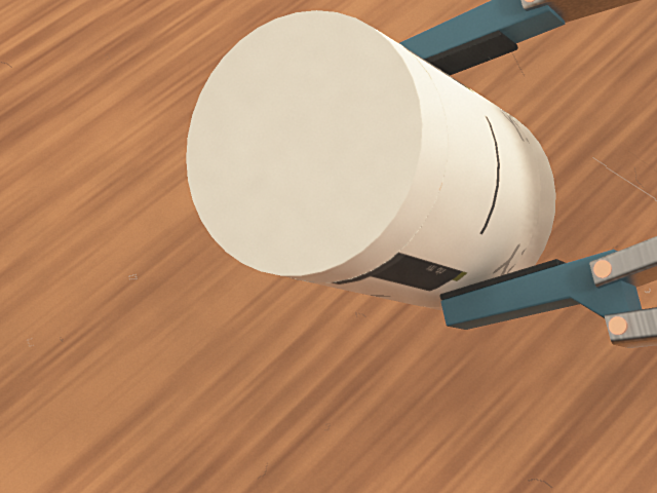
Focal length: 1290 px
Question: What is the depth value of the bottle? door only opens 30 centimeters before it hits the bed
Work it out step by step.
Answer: Actual size ≈ 6.3 cm
Edges: (345, 290), (401, 45)
Size in the image = sqrt((401 - 345)^2 + (290 - 45)^2) = 251 px
Depth = focal length * actual size / size in the image = 1290 * 6.3 / 251 = 32.4 cm
